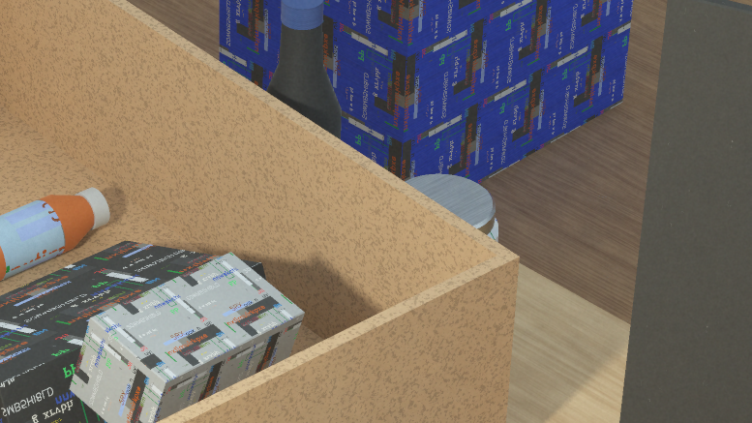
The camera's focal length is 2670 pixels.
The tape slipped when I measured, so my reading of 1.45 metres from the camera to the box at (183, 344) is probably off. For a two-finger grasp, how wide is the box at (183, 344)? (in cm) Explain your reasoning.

Distance from the camera ≈ 168.9 cm
Edges: (155, 286), (209, 396)
Size in the image = √((209 - 155)² + (396 - 286)²) = 123 px
Physical size = distance from the camera · size in the image / focal length = 168.9 · 123 / 2670 = 7.8 cm
